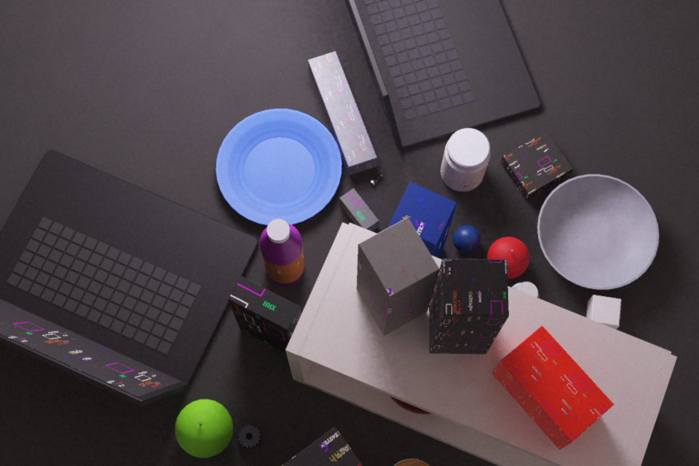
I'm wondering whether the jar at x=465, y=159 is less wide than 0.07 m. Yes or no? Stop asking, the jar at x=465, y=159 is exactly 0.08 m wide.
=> No.
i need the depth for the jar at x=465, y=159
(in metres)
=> 1.91 m.
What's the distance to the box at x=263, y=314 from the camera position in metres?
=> 1.73 m.
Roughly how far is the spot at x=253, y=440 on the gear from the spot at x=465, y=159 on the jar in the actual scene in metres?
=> 0.61 m.
